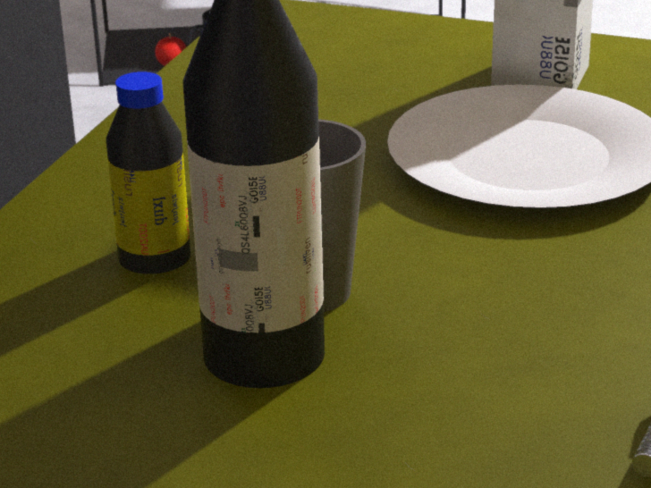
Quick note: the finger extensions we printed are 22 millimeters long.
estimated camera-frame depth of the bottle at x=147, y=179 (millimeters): 1002
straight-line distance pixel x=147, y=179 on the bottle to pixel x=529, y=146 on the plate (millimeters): 338
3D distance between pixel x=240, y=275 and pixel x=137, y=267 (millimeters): 178
